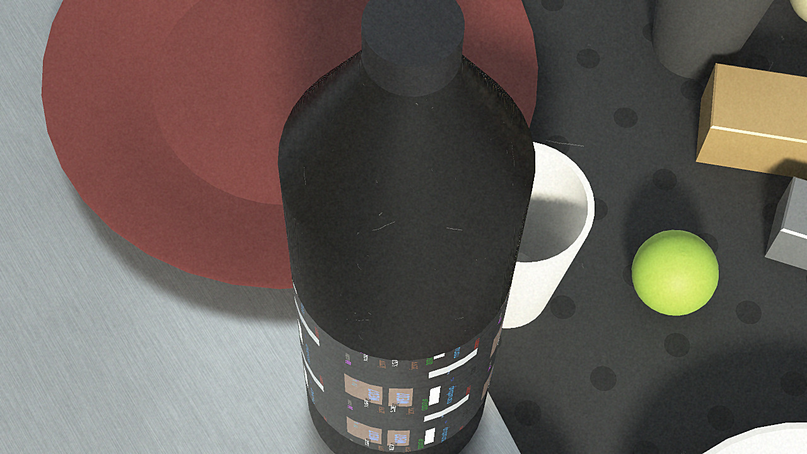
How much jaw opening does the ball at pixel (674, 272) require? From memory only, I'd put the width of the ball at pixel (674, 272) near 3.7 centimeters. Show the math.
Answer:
Depth ≈ 67.0 cm
Opposite edges: (632, 273), (718, 273)
Size in pixels = 718 - 632 = 86 px
Focal length ≈ 1360 px
Real size = depth × size in pixels / focal length = 67.0 × 86 / 1360 = 4.2 cm
